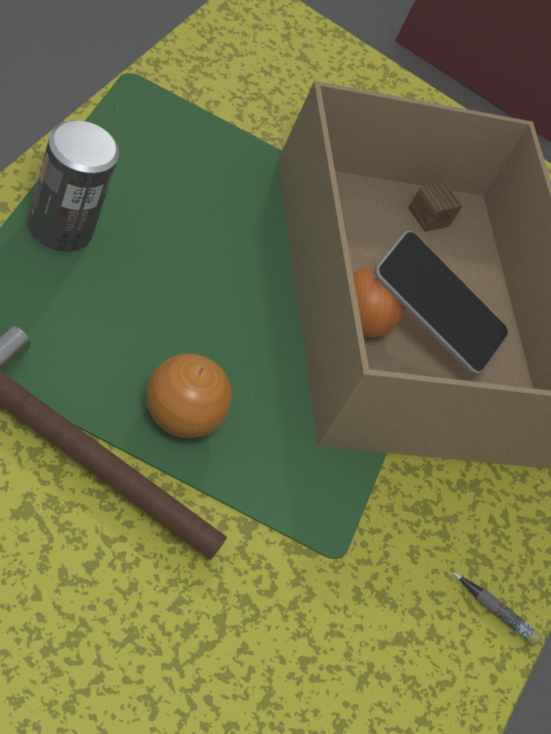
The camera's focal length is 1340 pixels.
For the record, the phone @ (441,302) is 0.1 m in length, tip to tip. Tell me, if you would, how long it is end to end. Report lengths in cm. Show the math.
Actual size = 10.0 cm (as stated)
No estimate is needed, so the answer is 10.0 cm.
